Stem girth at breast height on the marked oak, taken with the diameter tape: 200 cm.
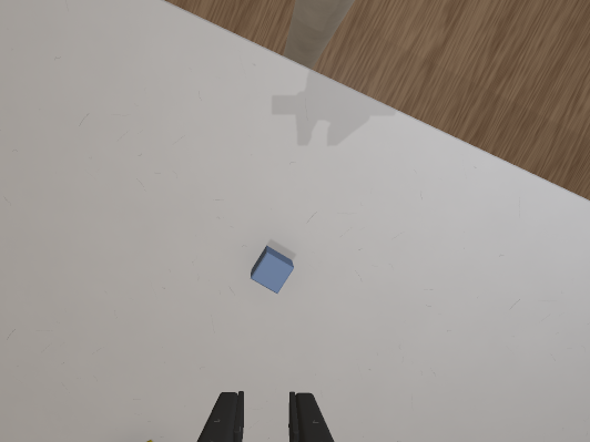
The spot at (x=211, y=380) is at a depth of 47.9 cm.
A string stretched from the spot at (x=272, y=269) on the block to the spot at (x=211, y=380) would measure 16.4 cm.
